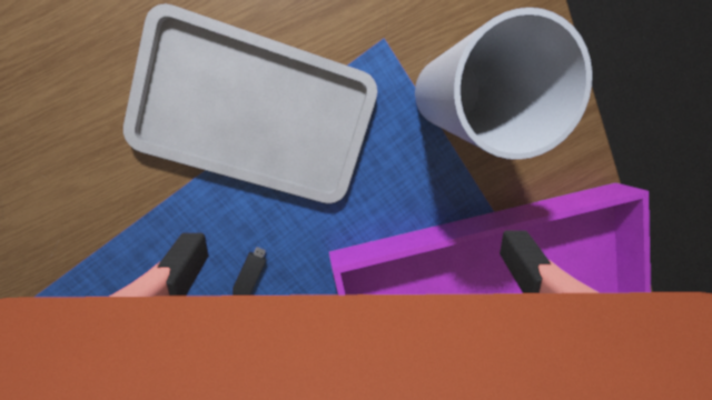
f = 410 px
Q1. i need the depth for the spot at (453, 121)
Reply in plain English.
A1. The distance from the camera to the spot at (453, 121) is 0.226 m.

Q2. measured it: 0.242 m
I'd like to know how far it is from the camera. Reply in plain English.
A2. Seen from the camera, the spot at (453, 121) lies at a depth of 0.242 m.

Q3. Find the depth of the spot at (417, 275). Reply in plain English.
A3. Along the camera's viewing axis, the spot at (417, 275) is 0.372 m out.

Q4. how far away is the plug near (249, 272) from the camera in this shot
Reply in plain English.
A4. The depth of the plug near (249, 272) is 0.346 m.

